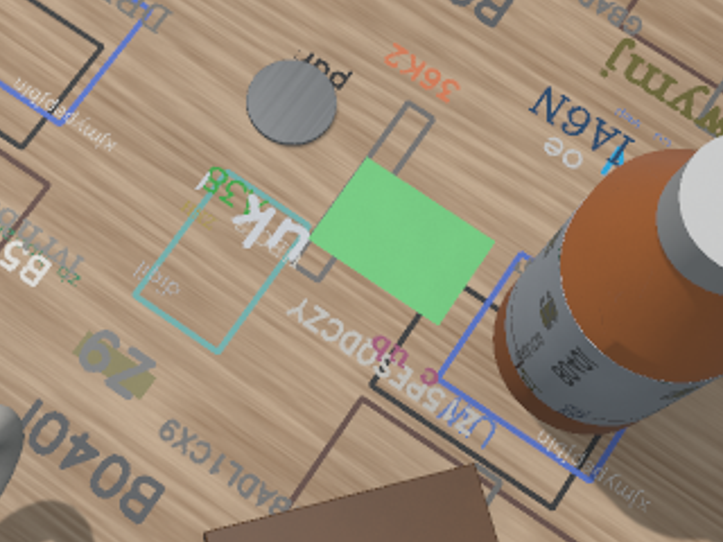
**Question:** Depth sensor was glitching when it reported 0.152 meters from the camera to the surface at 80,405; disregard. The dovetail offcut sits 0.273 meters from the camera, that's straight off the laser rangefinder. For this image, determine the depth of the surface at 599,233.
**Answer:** Roughly 0.296 meters

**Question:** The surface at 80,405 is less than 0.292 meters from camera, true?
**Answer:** No

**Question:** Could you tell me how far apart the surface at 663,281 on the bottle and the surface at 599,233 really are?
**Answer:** Roughly 0.019 meters

